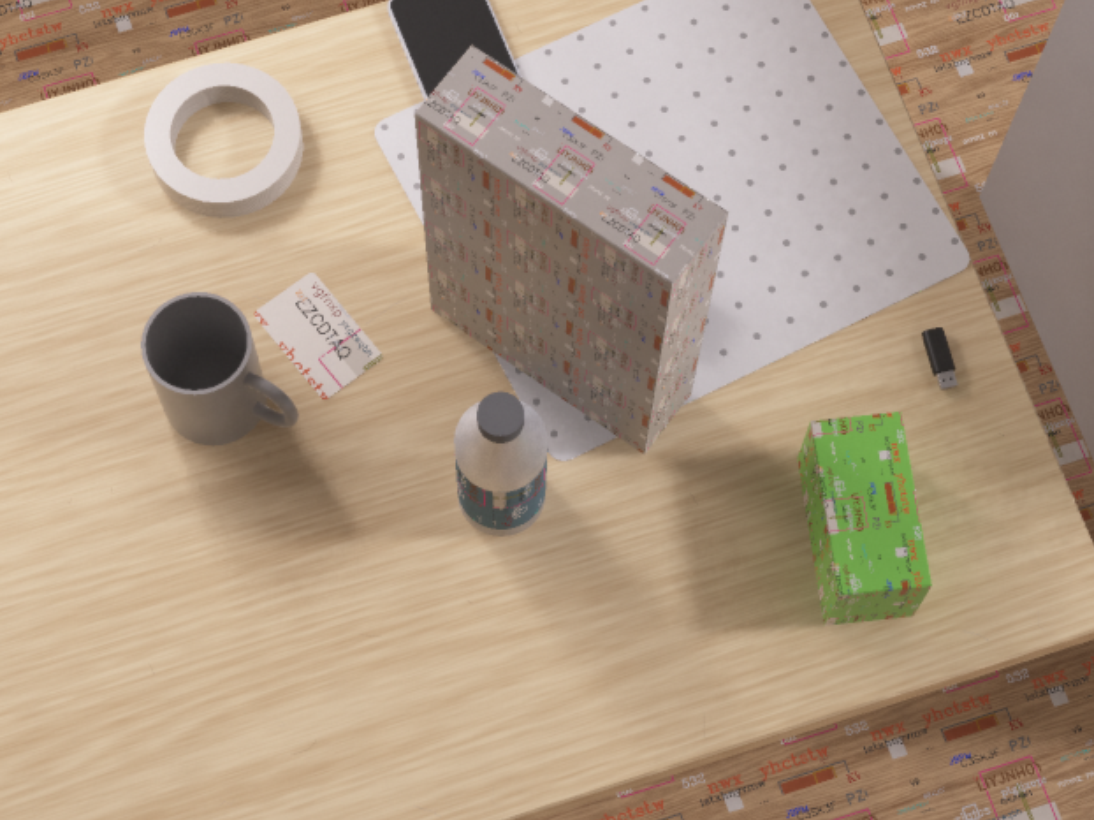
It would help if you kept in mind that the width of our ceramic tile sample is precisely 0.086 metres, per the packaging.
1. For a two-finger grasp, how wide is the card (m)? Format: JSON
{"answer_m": 0.05}
